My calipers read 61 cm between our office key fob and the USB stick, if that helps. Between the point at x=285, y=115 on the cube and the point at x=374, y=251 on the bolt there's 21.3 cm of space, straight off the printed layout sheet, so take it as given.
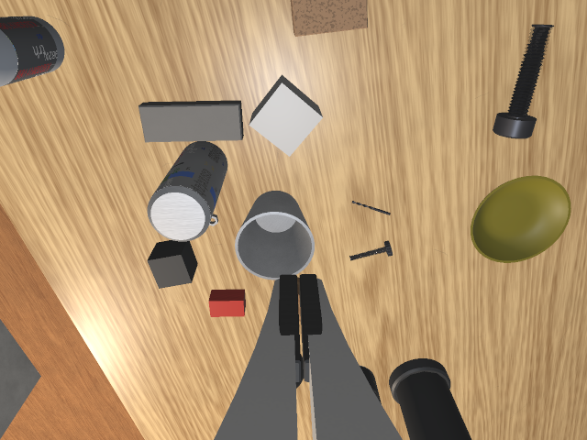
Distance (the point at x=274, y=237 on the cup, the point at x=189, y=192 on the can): 17.6 cm
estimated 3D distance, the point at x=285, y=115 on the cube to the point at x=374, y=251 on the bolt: 21.3 cm
